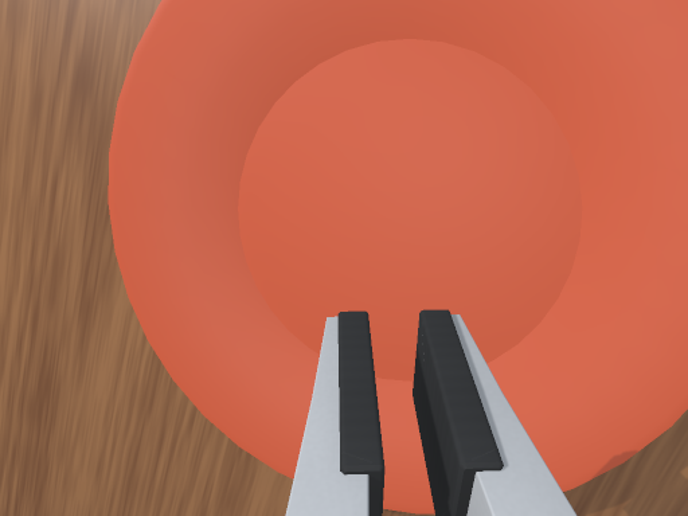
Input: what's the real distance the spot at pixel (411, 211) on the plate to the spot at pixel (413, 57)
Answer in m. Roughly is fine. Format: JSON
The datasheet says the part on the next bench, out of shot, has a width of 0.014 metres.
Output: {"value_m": 0.05}
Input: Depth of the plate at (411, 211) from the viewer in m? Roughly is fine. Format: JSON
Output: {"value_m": 0.16}
